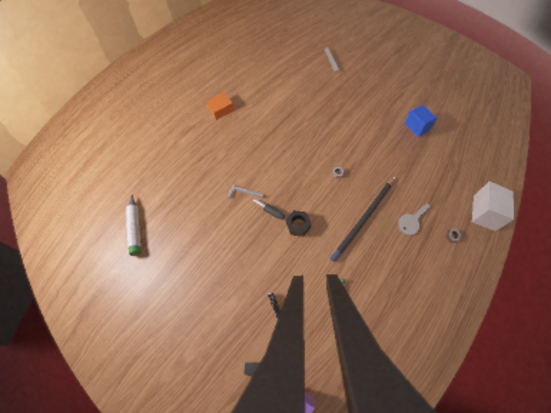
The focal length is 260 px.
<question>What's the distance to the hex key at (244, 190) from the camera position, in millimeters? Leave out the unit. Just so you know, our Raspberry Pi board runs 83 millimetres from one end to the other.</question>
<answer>328</answer>
